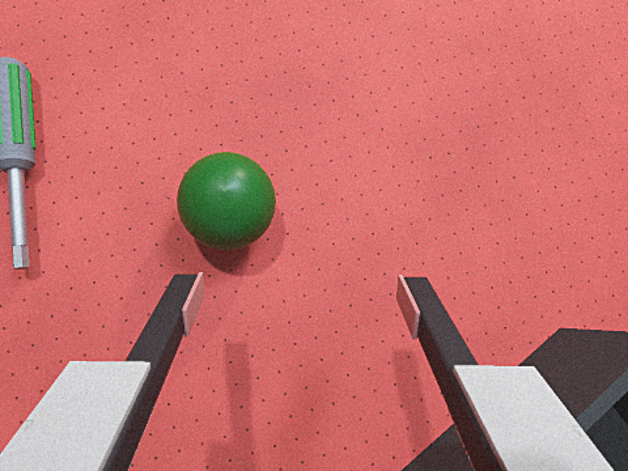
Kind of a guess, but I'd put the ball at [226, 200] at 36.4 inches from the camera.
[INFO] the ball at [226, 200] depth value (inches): 7.1
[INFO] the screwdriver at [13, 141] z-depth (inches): 7.7
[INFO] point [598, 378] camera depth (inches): 7.1
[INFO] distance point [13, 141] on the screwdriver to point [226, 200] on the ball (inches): 4
